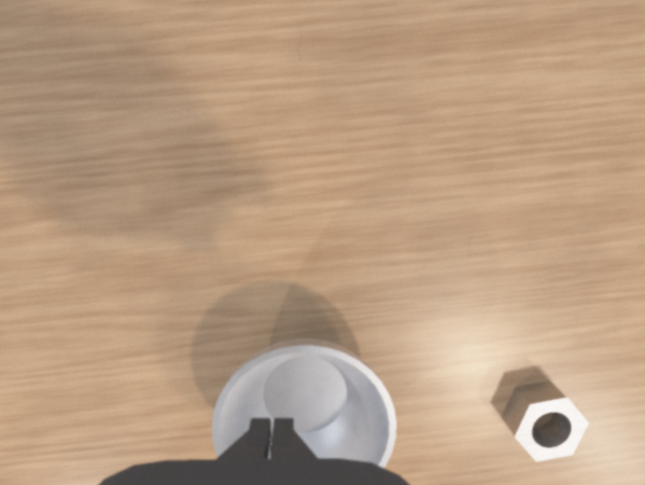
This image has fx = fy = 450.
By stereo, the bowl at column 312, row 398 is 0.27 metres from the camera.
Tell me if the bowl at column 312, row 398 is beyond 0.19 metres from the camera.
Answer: Yes
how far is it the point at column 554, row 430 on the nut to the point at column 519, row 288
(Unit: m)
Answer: About 0.09 metres
